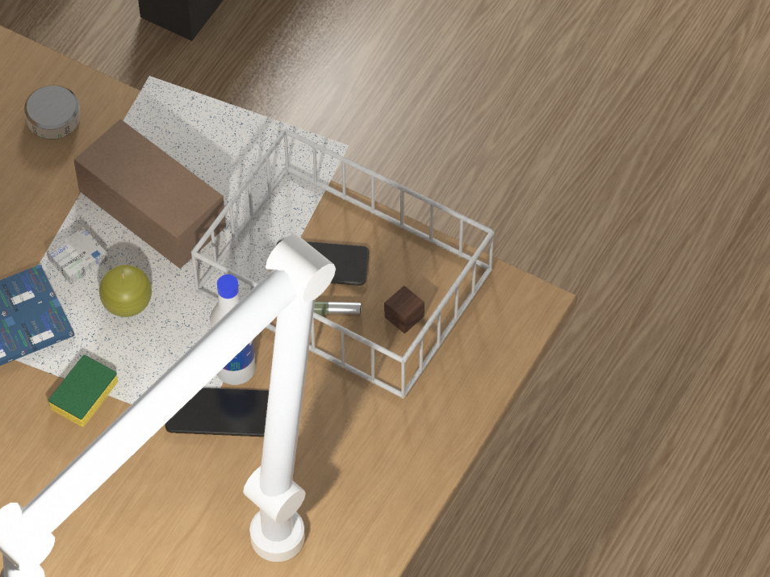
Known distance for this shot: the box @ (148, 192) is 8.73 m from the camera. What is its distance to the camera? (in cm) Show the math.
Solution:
Depth ≈ 873.0 cm (your figure)
There's nothing to calculate: the depth is 873.0 cm.
